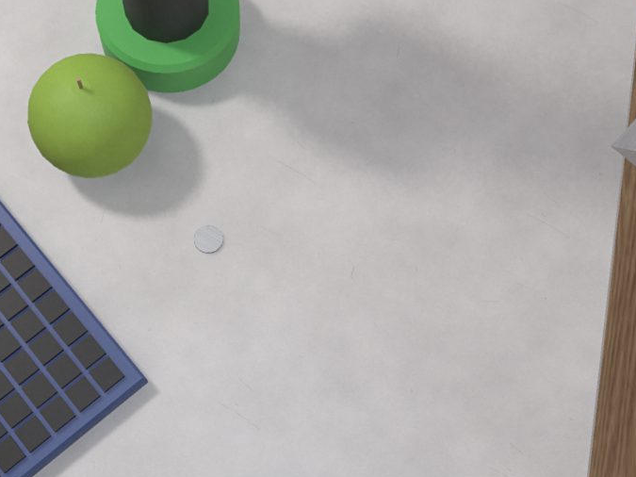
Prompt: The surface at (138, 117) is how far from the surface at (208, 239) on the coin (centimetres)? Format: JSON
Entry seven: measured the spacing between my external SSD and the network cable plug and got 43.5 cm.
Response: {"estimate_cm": 9.4}

